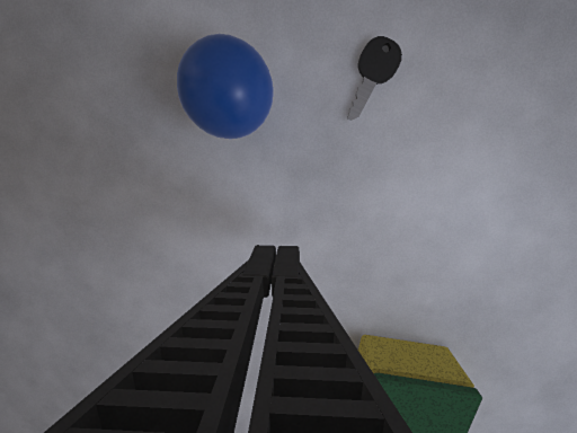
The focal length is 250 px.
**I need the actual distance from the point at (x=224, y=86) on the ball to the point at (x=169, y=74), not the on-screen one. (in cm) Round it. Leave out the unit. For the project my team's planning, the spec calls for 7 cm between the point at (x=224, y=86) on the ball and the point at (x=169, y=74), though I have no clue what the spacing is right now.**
6

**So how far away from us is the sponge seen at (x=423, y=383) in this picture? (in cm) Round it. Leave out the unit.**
14

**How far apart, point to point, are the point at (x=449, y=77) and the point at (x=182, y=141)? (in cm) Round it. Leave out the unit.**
15

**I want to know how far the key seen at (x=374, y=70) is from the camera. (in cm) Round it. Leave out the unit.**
13

